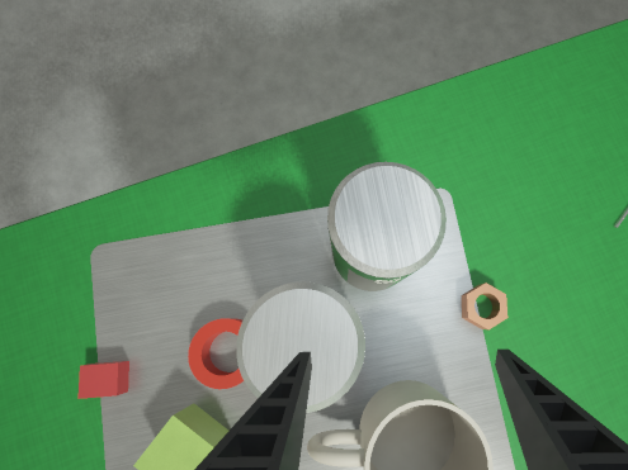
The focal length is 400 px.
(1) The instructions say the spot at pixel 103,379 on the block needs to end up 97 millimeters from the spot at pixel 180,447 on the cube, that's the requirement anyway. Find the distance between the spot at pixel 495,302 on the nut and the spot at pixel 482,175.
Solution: I get 113 millimeters.
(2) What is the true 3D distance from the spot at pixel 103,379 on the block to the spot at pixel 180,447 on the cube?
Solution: approx 82 millimeters
